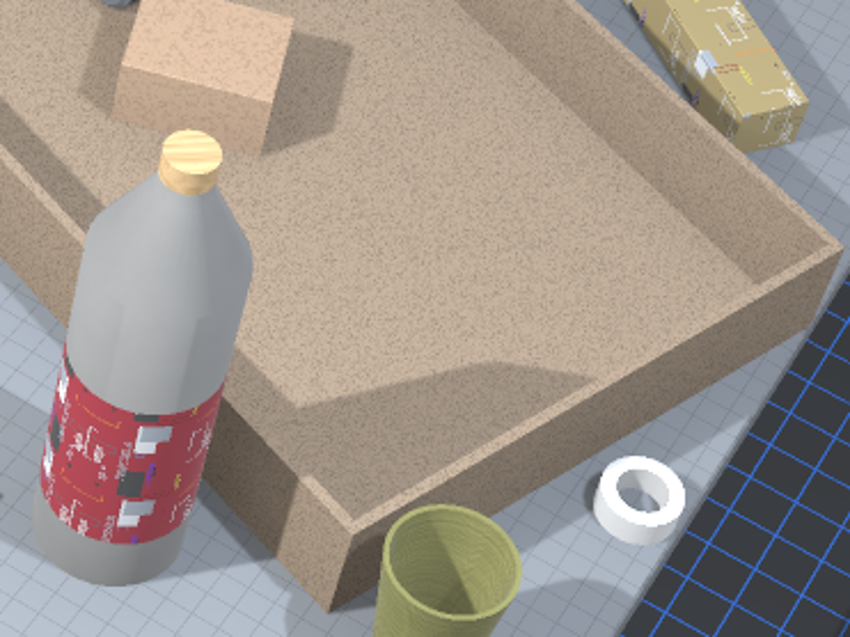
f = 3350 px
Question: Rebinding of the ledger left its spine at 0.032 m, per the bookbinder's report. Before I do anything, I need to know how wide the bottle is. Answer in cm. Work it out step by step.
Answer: Depth ≈ 174.5 cm
Edges: (65, 341), (225, 373)
Span in pixels = √((225 − 65)² + (373 − 341)²) = 163 px
True span = depth × span in pixels / focal length = 174.5 × 163 / 3350 = 8.5 cm
